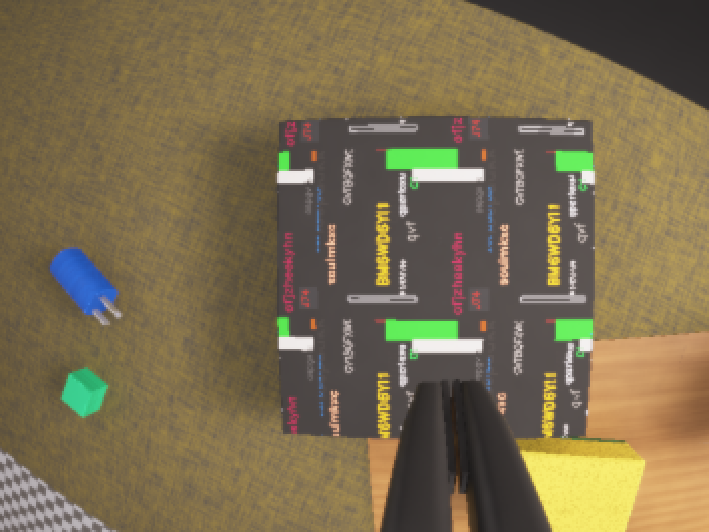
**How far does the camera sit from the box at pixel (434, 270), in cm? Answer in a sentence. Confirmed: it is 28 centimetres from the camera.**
No need to estimate: it's 28 centimetres.

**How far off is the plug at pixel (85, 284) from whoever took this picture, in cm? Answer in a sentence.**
It's 33.9 centimetres away.

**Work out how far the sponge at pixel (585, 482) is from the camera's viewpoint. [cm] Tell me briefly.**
Depth: 27.6 centimetres.

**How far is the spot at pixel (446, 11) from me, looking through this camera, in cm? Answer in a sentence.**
The camera is 32.1 centimetres from the spot at pixel (446, 11).

